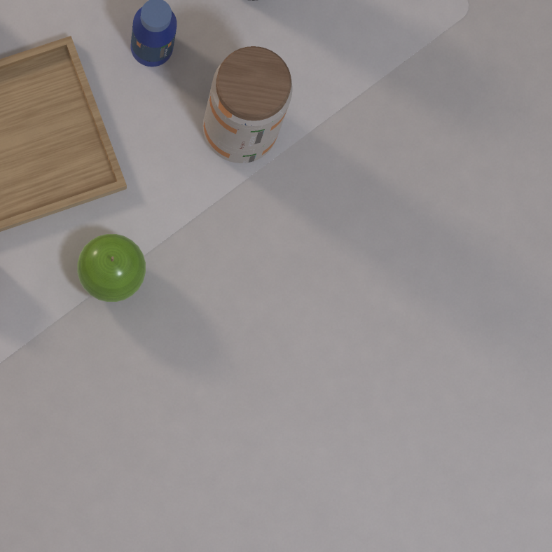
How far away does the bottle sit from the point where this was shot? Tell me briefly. 1.88 m or so.
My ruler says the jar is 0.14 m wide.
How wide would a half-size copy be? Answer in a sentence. That would be 0.07 m.
